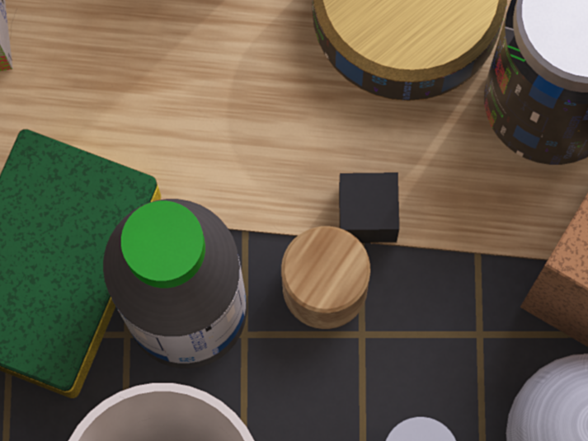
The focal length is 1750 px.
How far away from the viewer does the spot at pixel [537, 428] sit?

68.9 cm.

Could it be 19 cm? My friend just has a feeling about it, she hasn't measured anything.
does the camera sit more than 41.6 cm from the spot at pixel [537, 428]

Yes.

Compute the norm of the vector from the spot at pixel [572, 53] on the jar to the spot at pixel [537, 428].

14.8 cm.

